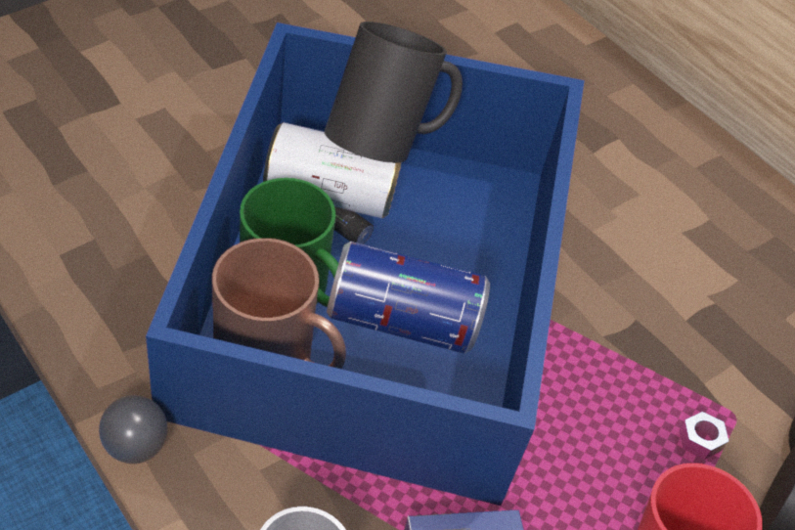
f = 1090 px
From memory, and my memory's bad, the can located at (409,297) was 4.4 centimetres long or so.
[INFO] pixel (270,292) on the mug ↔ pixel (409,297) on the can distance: 14.4 centimetres.
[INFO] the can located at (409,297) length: 12.1 centimetres.
